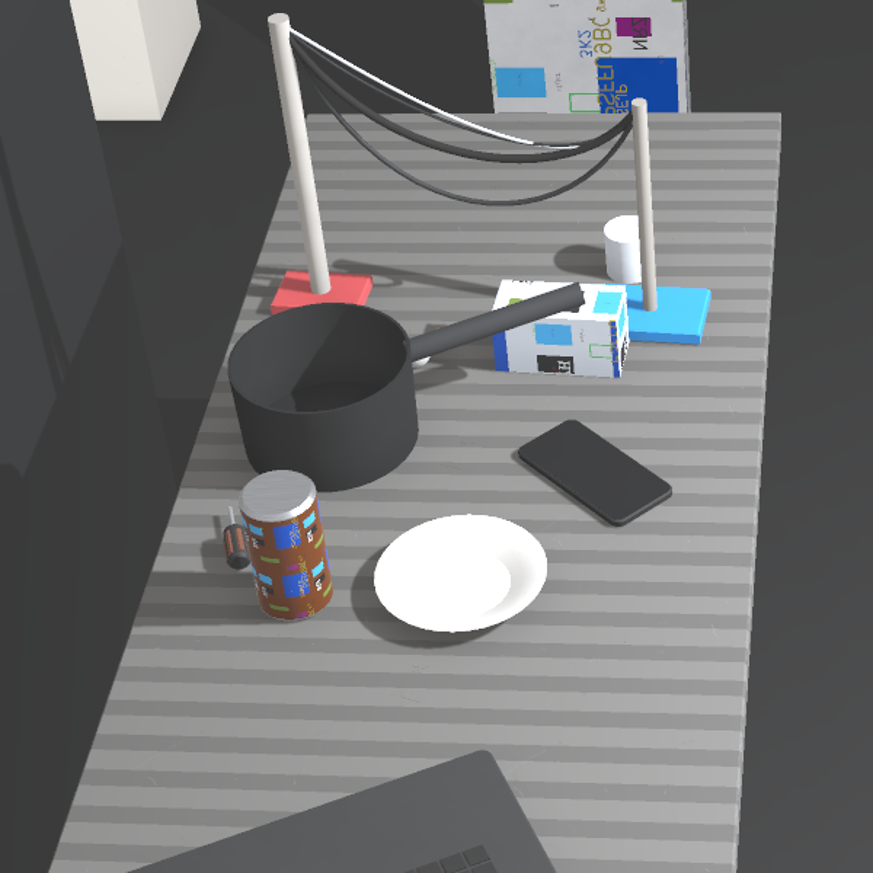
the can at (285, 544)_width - 0.06 m
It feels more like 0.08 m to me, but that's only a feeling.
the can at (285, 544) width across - 0.06 m
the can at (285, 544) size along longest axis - 0.13 m
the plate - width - 0.15 m
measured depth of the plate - 2.15 m
